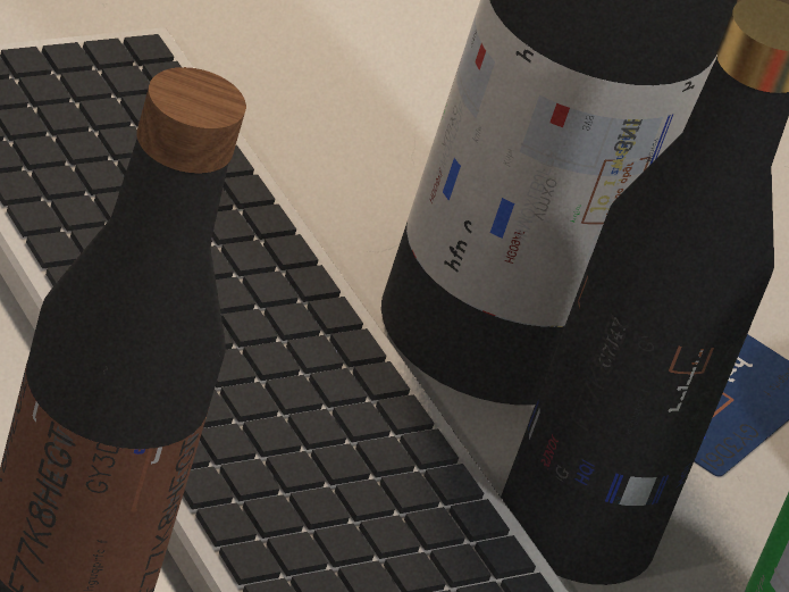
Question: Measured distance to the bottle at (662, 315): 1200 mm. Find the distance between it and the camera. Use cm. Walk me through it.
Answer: Distance = 120.0 cm (as stated)
No estimate is needed, so the answer is 120.0 cm.
